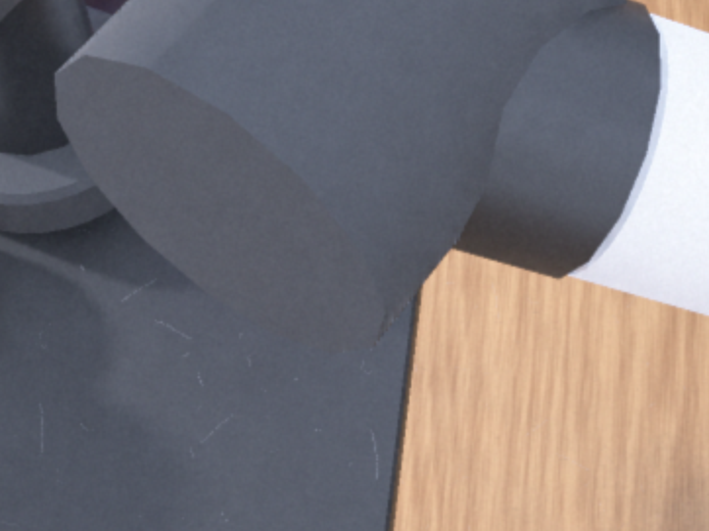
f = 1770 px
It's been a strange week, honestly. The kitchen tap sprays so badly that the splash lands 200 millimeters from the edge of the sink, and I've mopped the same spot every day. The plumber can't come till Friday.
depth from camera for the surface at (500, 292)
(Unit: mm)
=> 1653 millimeters.
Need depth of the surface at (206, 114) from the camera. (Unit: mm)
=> 392 millimeters.
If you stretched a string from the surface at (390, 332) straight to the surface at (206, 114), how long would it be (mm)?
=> 506 millimeters.
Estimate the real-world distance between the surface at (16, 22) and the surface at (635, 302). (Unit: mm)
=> 924 millimeters.
